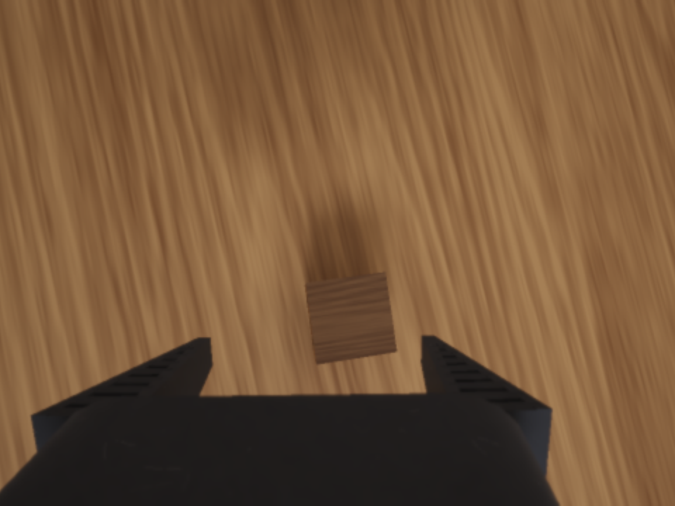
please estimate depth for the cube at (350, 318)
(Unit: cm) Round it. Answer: 23 centimetres.
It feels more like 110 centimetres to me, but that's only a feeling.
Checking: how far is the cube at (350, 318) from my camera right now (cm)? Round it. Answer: 23 centimetres.
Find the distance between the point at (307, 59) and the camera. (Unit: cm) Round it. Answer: 28 centimetres.
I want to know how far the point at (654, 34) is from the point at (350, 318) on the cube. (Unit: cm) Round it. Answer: 24 centimetres.
